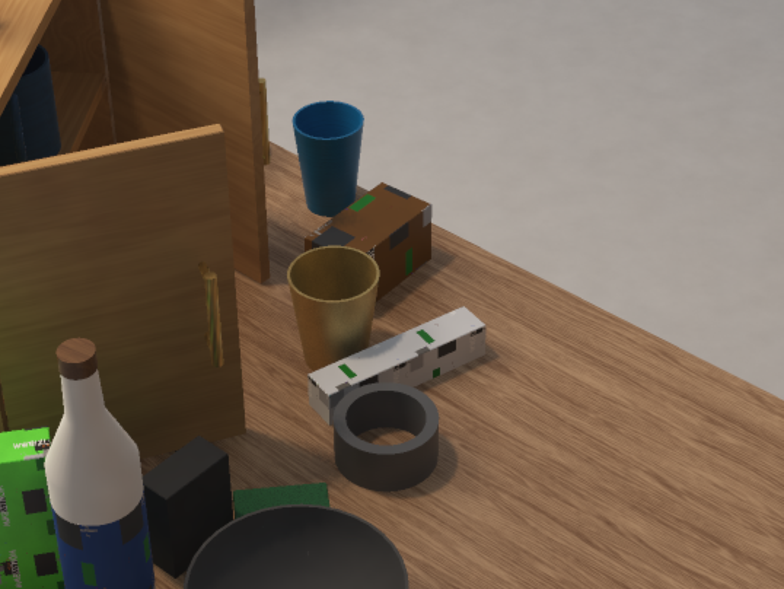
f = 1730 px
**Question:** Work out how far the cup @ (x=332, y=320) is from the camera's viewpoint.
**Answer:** 5.5ft from the camera.

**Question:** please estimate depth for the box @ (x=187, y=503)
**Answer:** It's roughly 4.9ft from the lens.

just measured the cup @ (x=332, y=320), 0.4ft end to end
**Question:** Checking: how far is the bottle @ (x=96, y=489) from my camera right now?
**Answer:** That's 4.8ft.

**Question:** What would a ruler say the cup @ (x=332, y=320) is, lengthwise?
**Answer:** According to the information above, 0.4ft.

